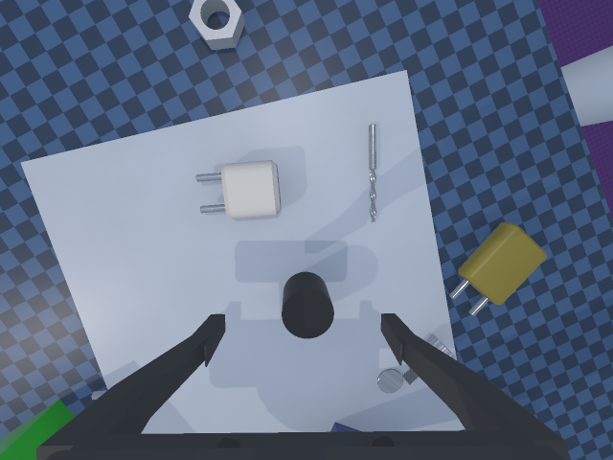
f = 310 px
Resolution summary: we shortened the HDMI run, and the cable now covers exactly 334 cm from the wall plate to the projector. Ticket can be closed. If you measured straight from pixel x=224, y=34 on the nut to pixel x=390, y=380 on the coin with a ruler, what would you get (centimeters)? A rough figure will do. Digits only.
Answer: 25
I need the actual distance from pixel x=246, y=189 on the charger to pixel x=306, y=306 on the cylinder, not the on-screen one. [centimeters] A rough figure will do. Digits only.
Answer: 8
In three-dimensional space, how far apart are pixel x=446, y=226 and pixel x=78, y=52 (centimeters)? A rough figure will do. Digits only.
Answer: 26
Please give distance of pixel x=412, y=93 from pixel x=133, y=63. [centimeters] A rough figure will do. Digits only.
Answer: 17
